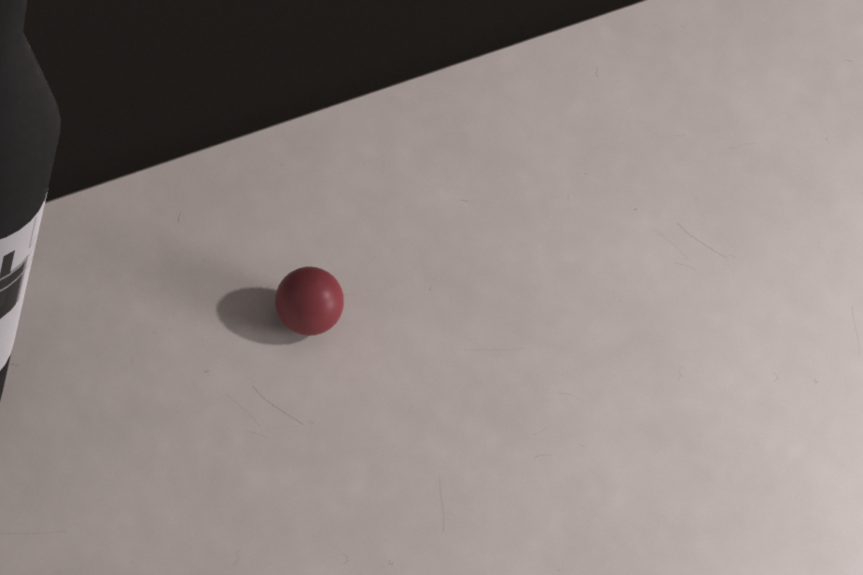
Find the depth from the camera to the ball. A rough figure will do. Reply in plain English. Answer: The camera depth at the ball is 1.4 meters.
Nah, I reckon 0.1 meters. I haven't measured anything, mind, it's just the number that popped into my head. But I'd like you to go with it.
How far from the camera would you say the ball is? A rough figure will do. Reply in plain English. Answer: Measured from the camera, the ball is 1.4 meters away.
